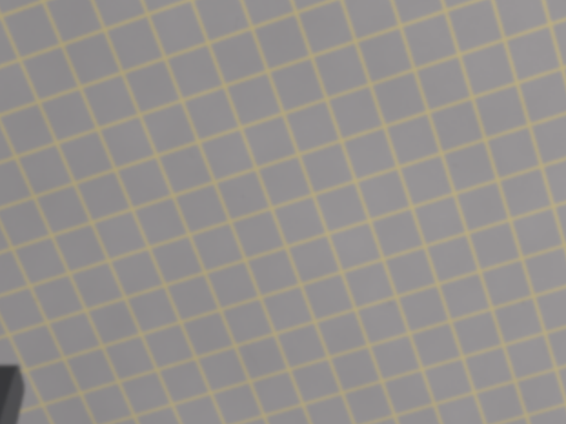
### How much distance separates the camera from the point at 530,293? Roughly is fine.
~37 centimeters.

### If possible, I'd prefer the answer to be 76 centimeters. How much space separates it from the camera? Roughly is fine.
~37 centimeters.

